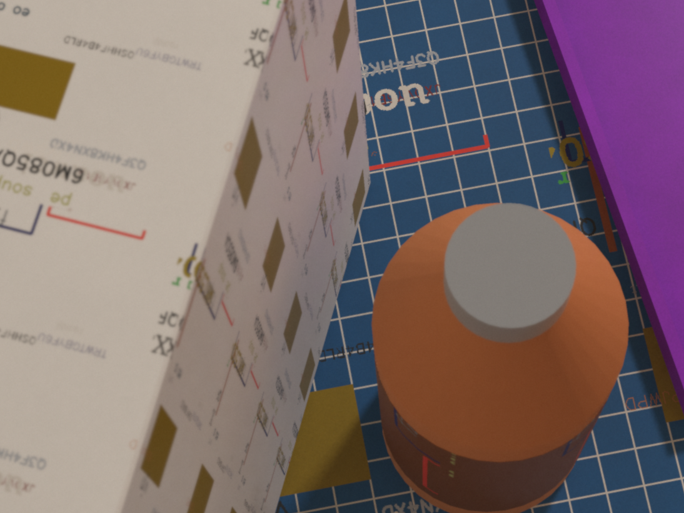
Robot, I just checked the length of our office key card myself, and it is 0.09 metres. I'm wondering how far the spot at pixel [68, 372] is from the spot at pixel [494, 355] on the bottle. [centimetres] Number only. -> 11.8
